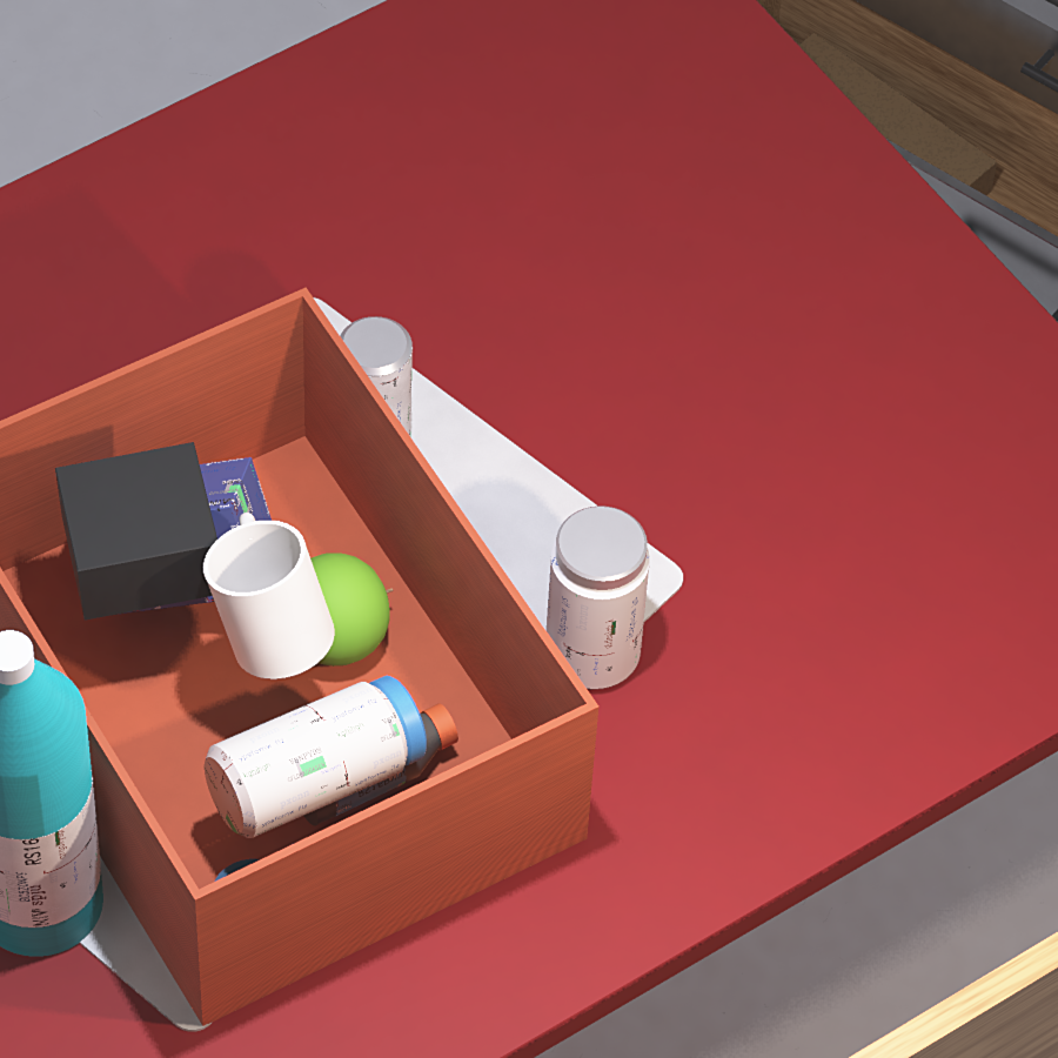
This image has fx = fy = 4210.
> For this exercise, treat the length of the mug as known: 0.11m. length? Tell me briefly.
0.11m end to end.
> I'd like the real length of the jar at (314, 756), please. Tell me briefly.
0.15m end to end.
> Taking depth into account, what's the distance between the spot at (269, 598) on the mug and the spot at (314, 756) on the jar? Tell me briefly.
It comes to 0.11m.
